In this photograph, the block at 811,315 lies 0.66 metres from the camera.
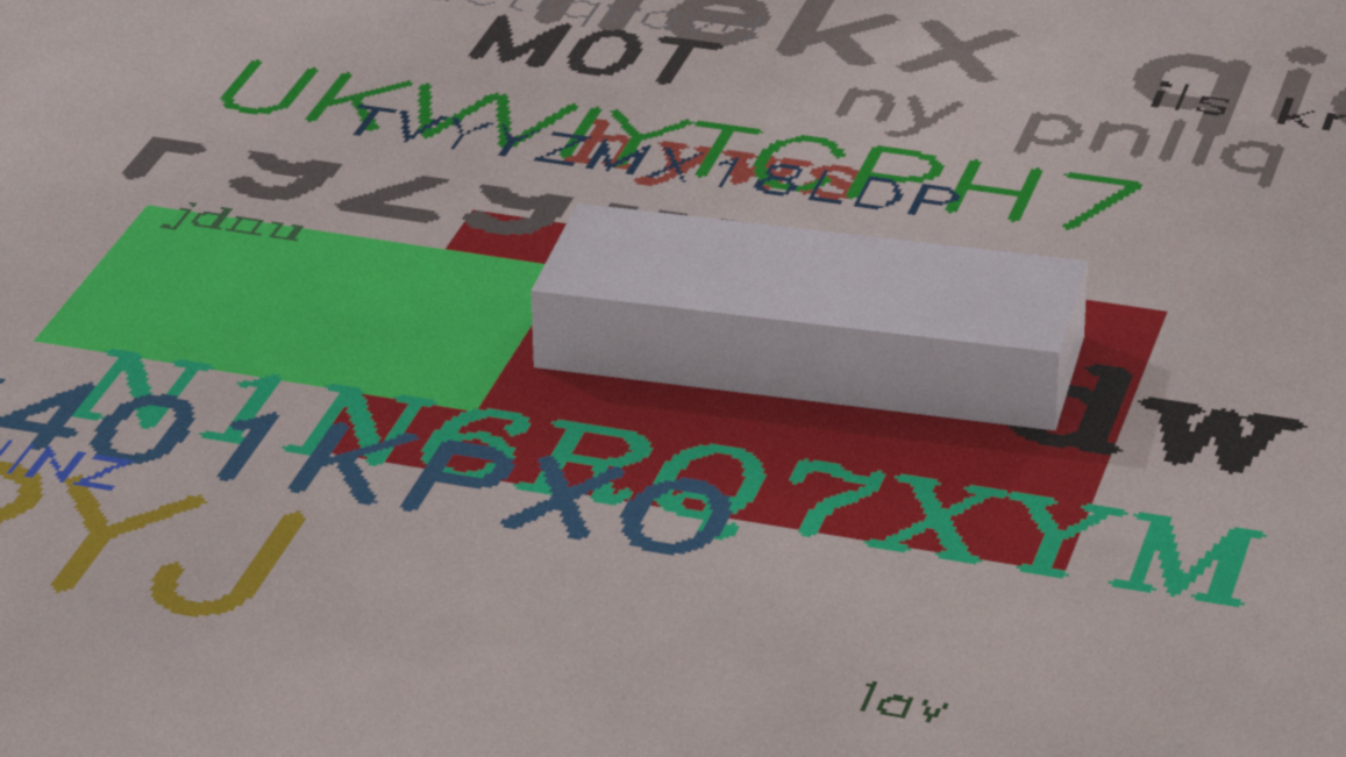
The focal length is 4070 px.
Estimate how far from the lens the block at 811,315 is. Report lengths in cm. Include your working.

Depth ≈ 66.0 cm (given)
So the depth is 66.0 cm.
